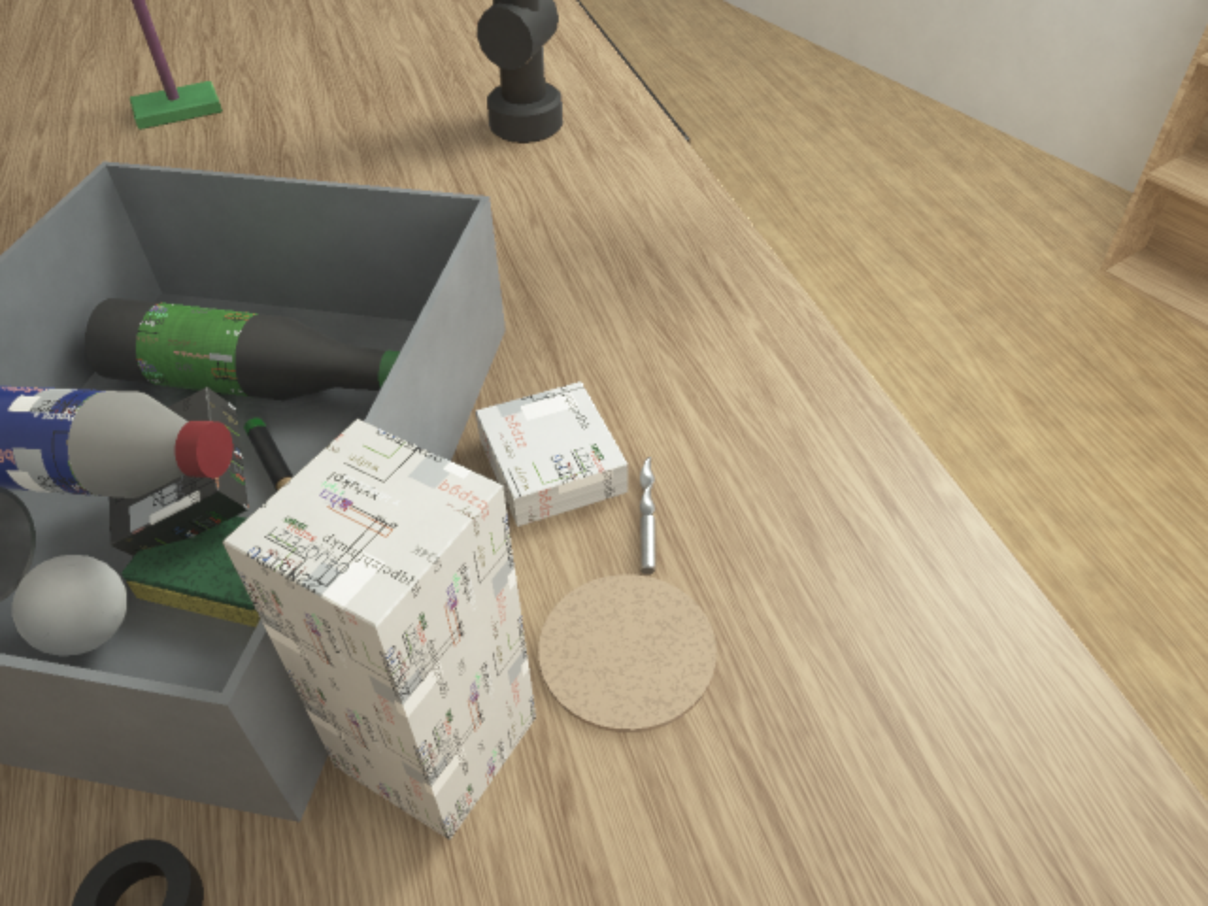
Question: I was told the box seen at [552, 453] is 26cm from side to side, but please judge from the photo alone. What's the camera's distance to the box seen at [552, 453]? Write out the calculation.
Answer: Actual size: about 8.0 cm
Edges: (493, 469), (609, 433)
Size in pixels = sqrt((609 - 493)^2 + (469 - 433)^2) = 121 px
Focal length: about 940 px
Distance from the camera = focal length * actual size / size in pixels = 940 * 8.0 / 121 = 62.1 cm
